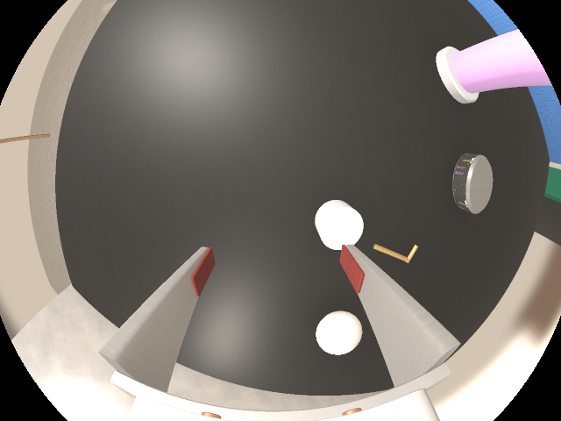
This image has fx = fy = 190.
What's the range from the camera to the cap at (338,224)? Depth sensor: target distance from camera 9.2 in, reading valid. 9.2 in.
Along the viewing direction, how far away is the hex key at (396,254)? 11.1 in.
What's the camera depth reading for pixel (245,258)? 11.6 in.
